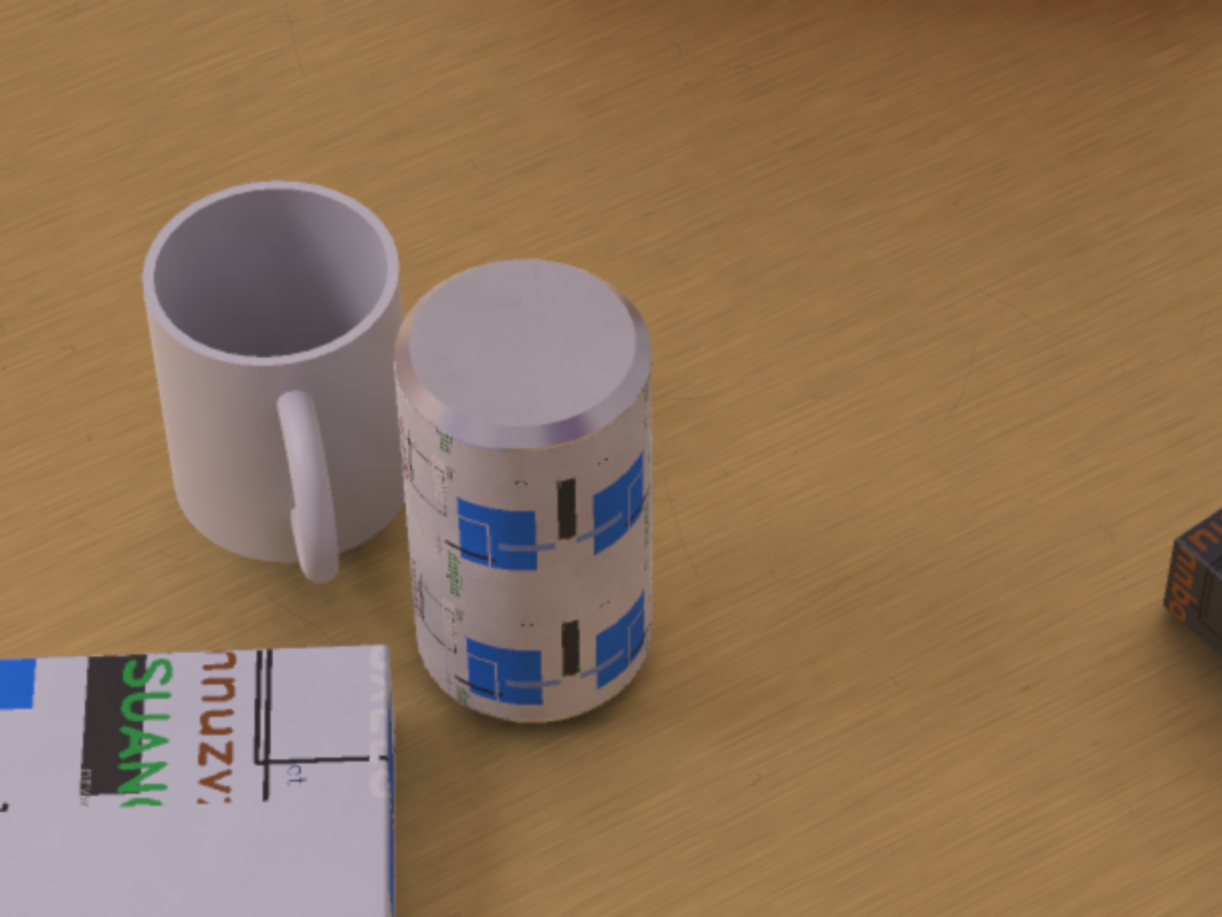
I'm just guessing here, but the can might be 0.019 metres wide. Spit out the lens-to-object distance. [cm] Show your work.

Physical size ≈ 6.4 cm
Opposite edges: (404, 491), (651, 491)
Size in pixels = 651 - 404 = 247 px
Focal length ≈ 3630 px
Depth = focal length · physical size / size in pixels = 3630 · 6.4 / 247 = 94.1 cm
